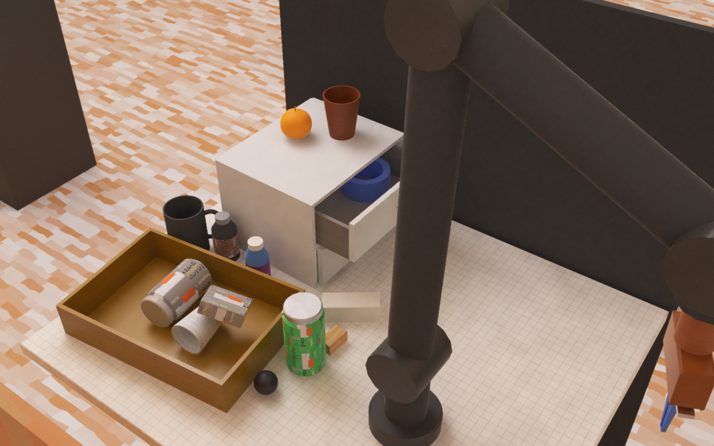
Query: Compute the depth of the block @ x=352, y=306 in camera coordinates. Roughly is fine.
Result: 1.5 m
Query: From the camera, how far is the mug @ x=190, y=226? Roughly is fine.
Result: 1.6 m
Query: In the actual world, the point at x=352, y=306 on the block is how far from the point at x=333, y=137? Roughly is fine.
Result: 0.4 m
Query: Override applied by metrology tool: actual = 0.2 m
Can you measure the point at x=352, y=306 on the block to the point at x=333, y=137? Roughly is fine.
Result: 0.2 m
